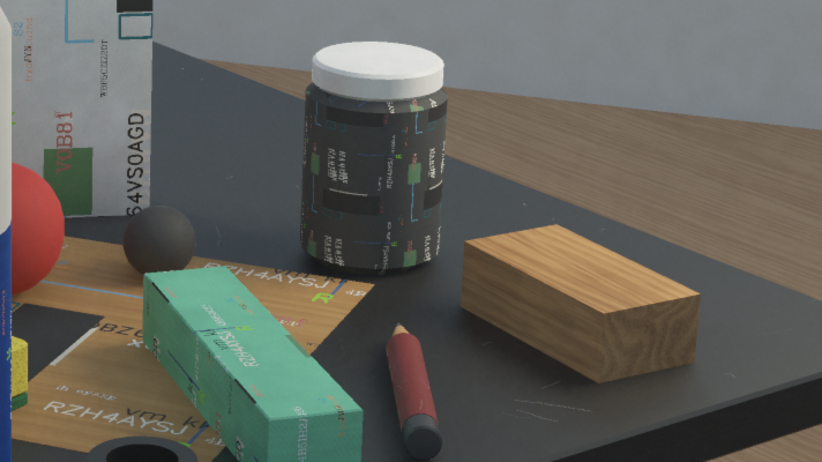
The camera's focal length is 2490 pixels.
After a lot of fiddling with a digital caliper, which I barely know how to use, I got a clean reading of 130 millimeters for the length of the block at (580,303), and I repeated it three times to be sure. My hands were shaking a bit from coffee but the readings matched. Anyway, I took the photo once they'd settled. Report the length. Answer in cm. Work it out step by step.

Physical size = 13.0 cm, as given
No estimate is needed, so the answer is 13.0 cm.
